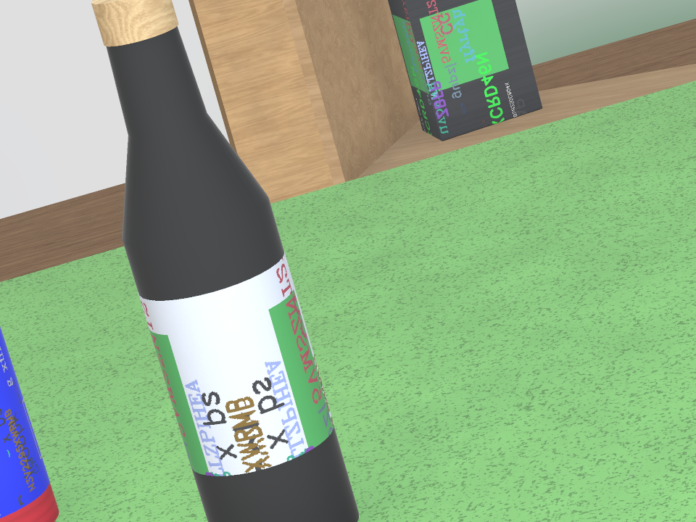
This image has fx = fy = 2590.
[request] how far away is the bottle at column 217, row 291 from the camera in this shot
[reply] 1001 millimetres.
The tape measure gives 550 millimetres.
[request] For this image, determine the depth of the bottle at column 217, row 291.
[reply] 550 millimetres.
